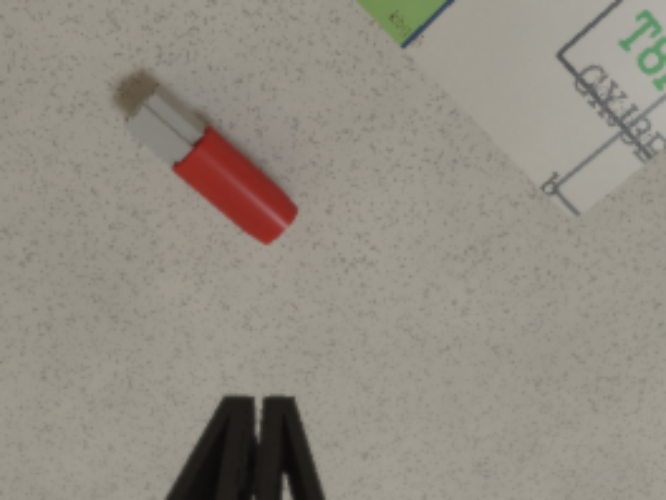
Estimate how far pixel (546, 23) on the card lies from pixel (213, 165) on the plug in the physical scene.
Close to 8.5 centimeters.
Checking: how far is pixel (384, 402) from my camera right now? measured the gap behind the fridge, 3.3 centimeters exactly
The depth is 28.2 centimeters.
